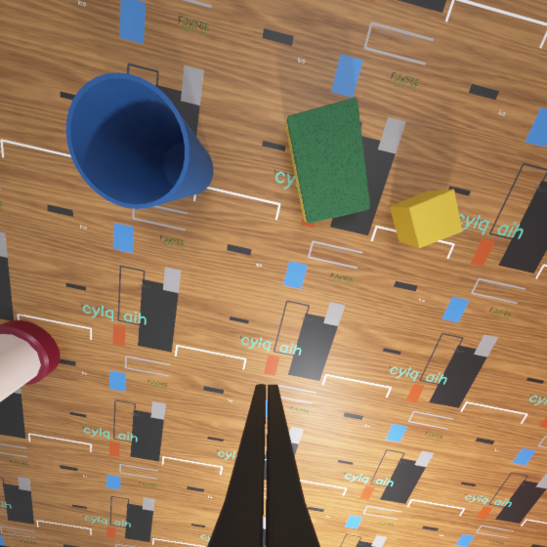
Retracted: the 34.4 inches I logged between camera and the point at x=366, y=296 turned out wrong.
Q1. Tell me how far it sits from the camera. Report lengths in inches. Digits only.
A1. 12

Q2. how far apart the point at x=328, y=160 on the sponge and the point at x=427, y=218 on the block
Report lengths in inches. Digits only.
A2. 4.4

